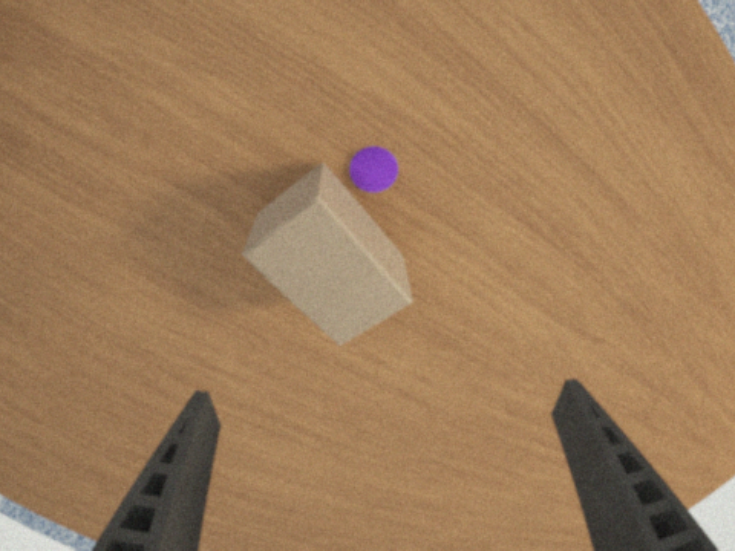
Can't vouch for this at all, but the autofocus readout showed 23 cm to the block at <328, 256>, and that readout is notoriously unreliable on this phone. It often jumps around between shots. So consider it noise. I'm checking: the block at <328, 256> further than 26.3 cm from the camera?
no
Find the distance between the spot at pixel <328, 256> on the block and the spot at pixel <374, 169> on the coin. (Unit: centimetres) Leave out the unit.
5.4
